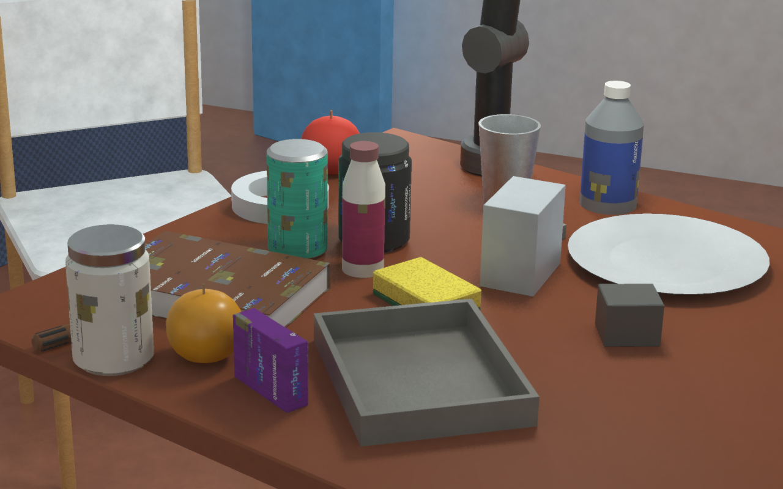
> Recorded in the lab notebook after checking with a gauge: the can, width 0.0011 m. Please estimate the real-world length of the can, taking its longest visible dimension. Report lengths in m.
0.13 m
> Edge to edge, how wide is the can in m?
It looks closer to 0.06 m, so I'd double-check that 0.0011 m.
